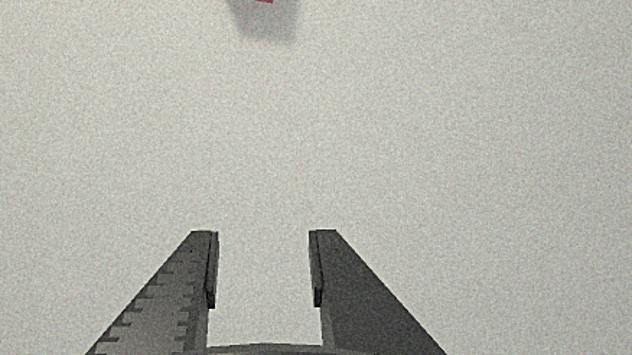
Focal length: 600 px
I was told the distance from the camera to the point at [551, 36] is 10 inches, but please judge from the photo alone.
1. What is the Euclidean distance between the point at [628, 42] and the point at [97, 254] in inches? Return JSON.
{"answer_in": 12.3}
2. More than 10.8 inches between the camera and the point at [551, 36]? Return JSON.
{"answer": true}
